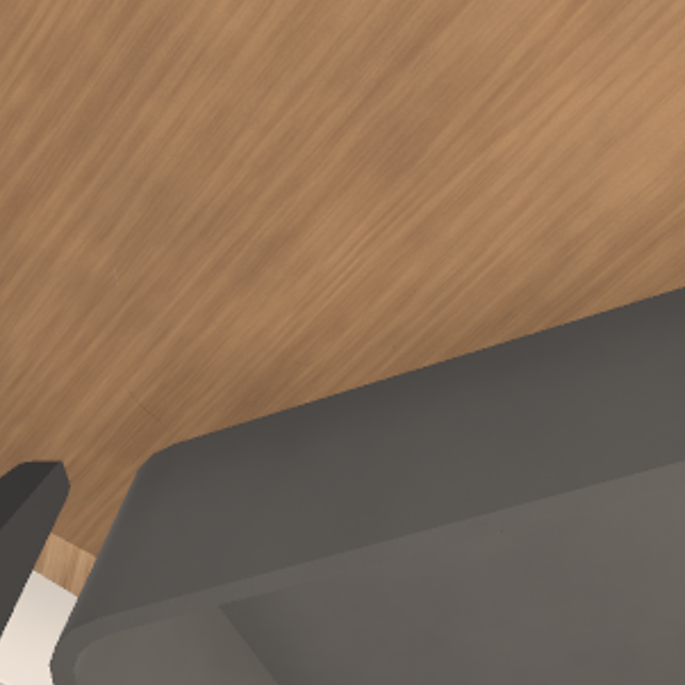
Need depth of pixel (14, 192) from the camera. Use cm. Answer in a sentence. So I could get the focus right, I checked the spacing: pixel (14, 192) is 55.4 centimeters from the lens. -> It's 55.4 centimeters, as stated.
